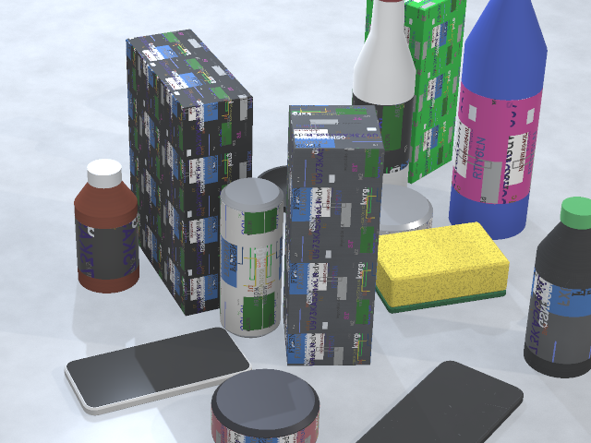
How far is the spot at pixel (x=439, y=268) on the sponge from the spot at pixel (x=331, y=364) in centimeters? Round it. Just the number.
14
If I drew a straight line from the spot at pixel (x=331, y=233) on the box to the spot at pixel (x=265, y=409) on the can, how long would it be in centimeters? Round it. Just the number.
15
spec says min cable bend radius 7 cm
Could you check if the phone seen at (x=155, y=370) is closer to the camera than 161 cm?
yes
